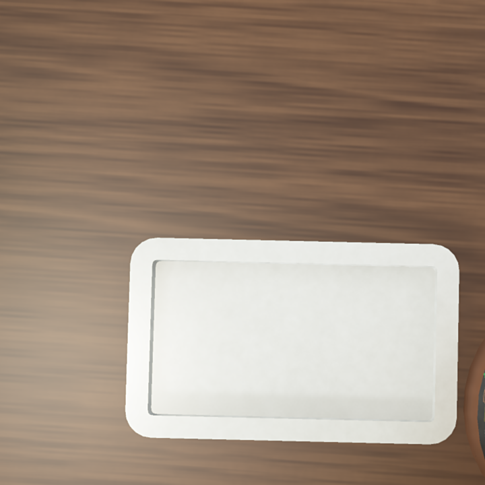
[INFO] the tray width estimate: 5.9 cm
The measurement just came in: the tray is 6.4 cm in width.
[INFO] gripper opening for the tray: 6.4 cm
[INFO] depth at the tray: 45.4 cm
